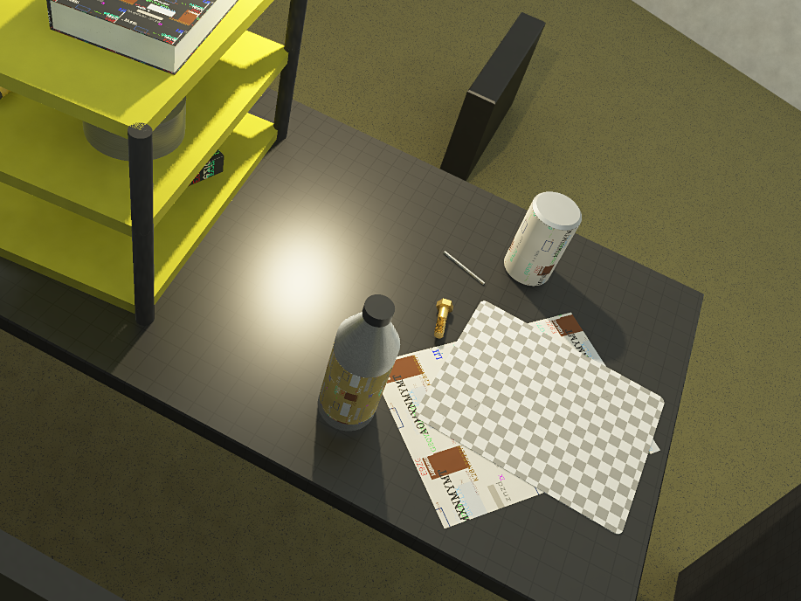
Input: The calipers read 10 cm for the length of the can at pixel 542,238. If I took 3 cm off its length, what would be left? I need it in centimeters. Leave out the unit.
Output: 7
